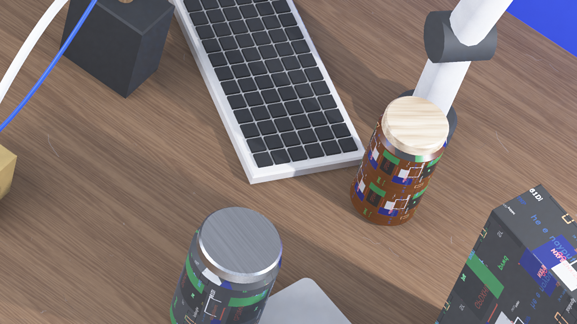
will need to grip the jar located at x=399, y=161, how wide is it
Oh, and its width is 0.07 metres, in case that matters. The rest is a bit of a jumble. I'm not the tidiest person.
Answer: 0.07 metres
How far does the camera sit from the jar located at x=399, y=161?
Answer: 2.12 metres
